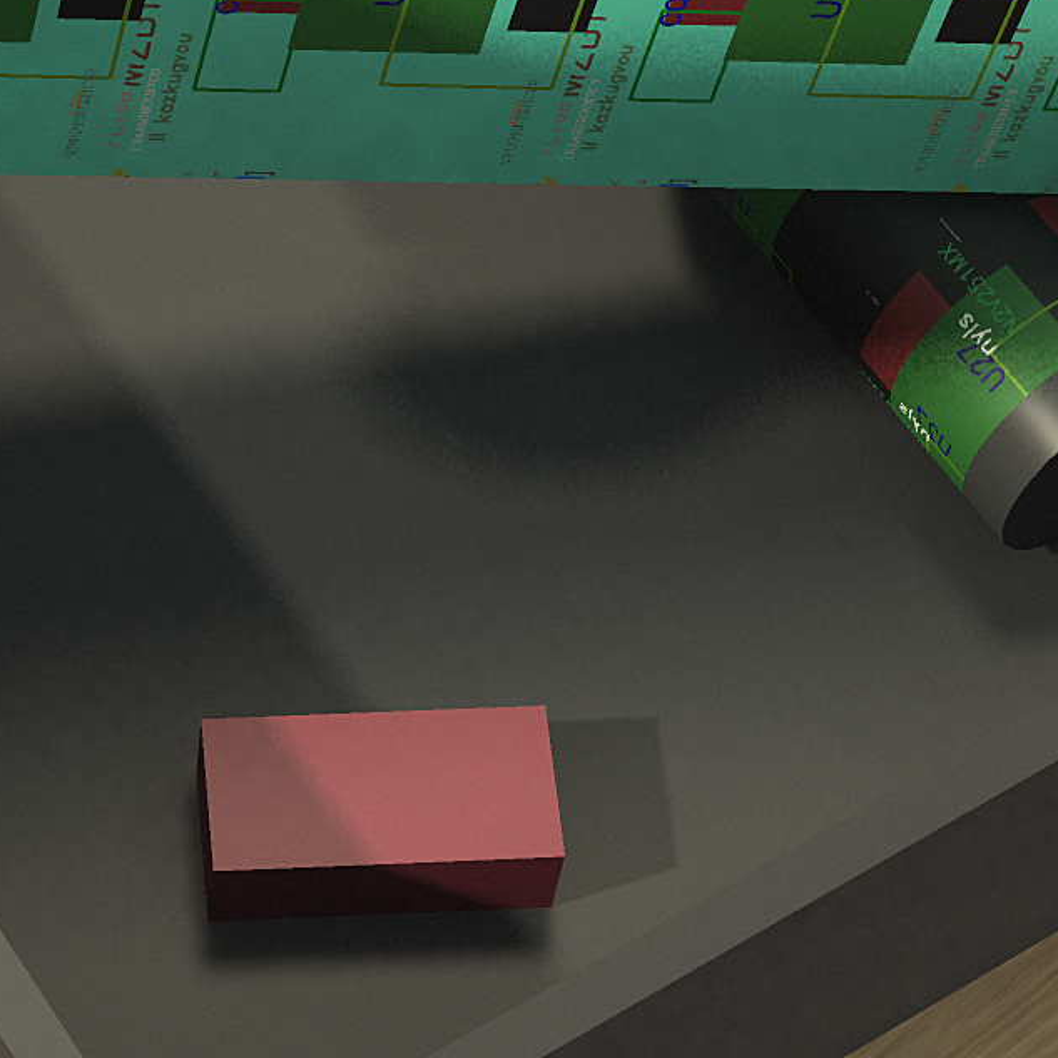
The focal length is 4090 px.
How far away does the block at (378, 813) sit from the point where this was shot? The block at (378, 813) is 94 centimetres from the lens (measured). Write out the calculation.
Depth = 94.0 cm (given)
So the depth is 94.0 cm.
